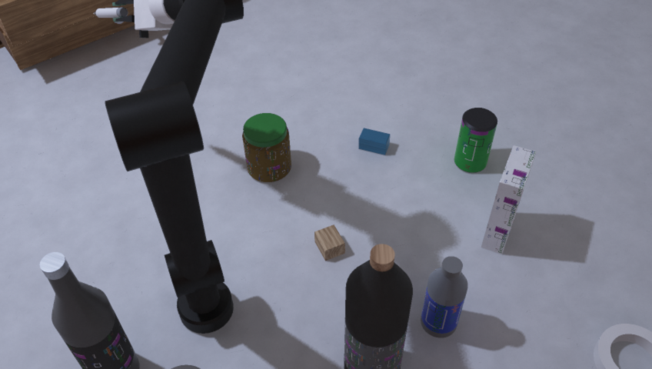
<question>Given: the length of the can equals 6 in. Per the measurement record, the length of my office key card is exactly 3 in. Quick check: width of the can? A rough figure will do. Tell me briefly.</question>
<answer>3 in wide.</answer>
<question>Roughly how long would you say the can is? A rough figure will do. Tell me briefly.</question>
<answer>6 in, as you mentioned.</answer>
